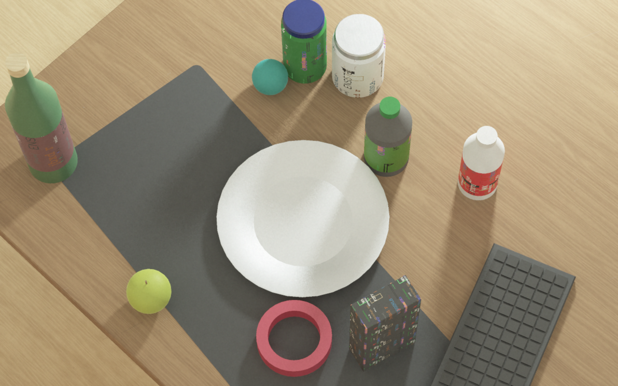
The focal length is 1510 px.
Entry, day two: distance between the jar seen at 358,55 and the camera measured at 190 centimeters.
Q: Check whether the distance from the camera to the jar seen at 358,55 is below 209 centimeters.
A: Yes.
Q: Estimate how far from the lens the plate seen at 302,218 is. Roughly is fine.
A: ~192 centimeters.
